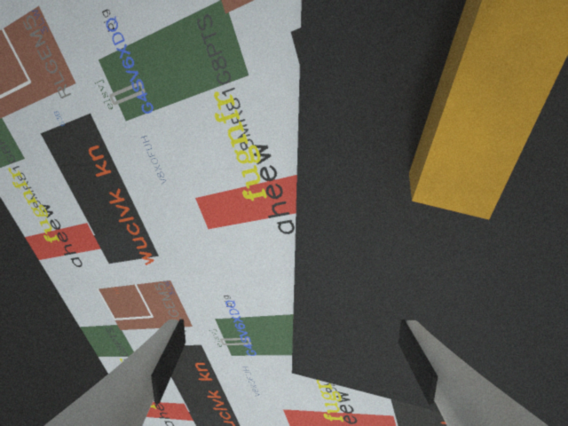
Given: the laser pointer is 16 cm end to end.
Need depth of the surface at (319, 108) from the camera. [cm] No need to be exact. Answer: About 24 cm.
